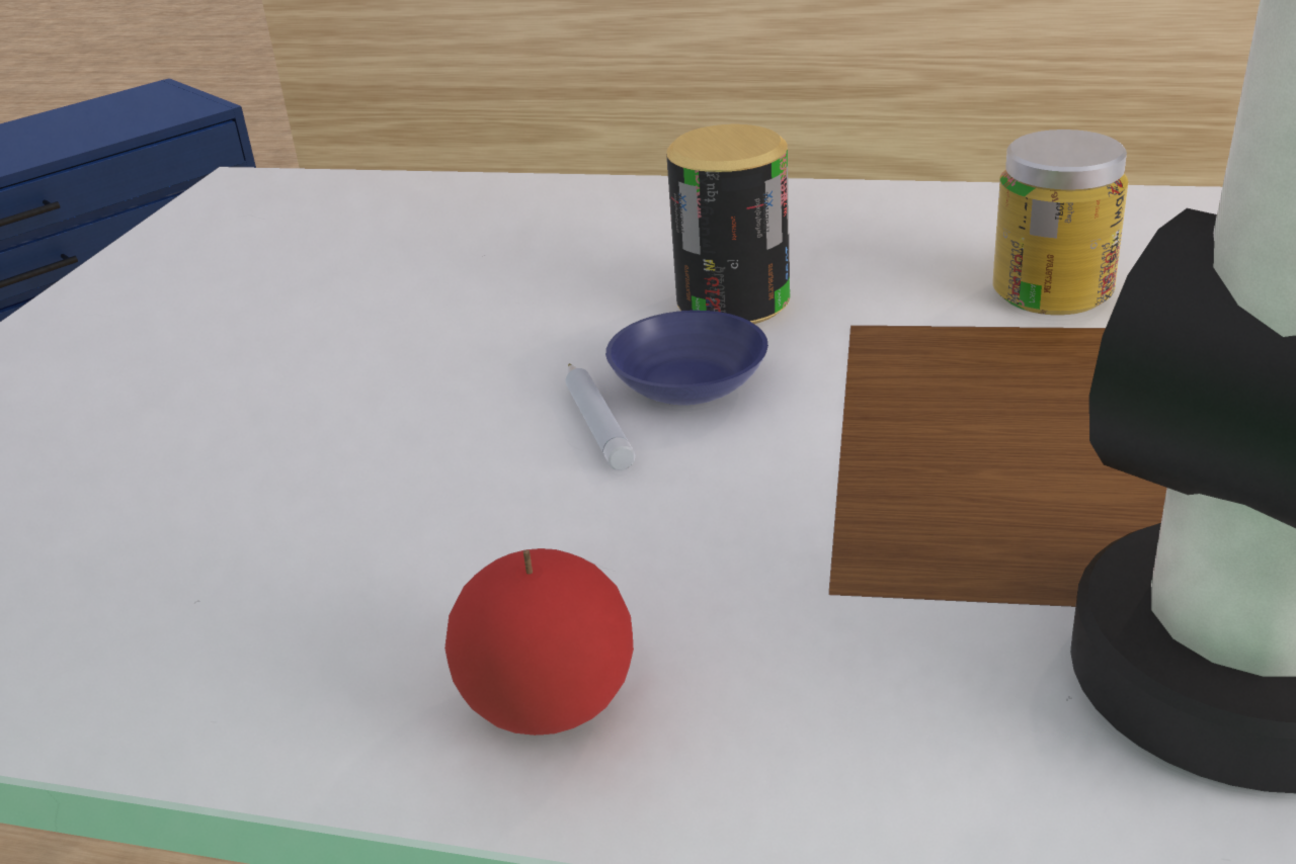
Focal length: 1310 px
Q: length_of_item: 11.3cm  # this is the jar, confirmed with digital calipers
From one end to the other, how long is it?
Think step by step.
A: Physical span = 11.3 cm, as given
There's nothing to calculate: the length is 11.3 cm.
